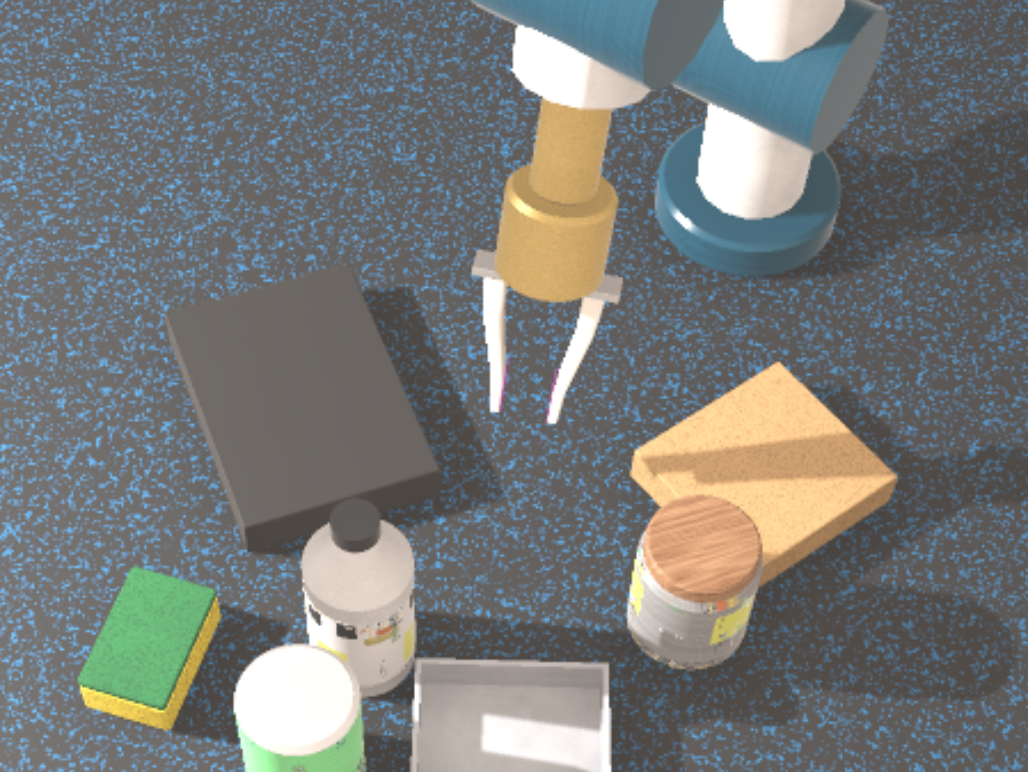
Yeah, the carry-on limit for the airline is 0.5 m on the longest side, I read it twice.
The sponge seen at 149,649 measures 0.07 m across.
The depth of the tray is 1.21 m.
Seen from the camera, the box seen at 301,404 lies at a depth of 1.31 m.
